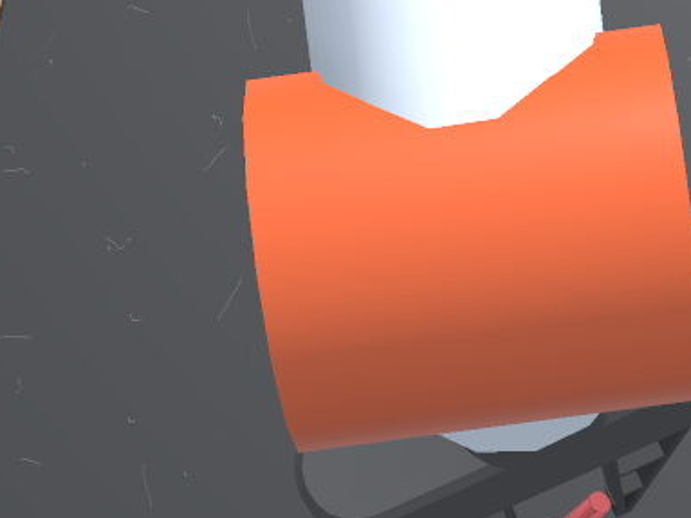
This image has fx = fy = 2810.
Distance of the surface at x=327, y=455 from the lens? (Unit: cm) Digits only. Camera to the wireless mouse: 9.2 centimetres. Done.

74.8

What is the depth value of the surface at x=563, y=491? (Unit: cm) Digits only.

109.7

